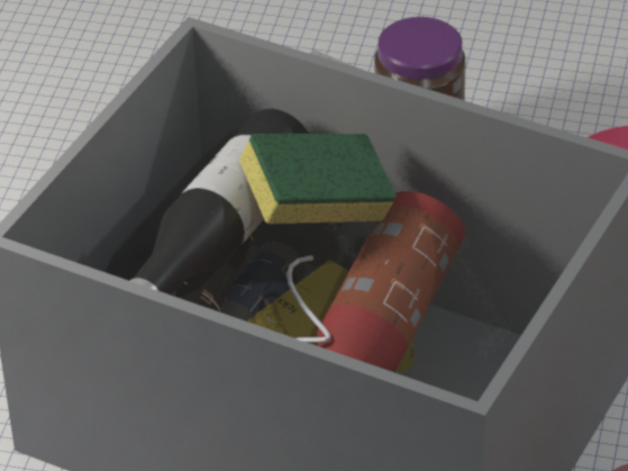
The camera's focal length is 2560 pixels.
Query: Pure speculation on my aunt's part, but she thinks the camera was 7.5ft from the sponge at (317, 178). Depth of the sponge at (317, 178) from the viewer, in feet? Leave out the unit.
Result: 6.4
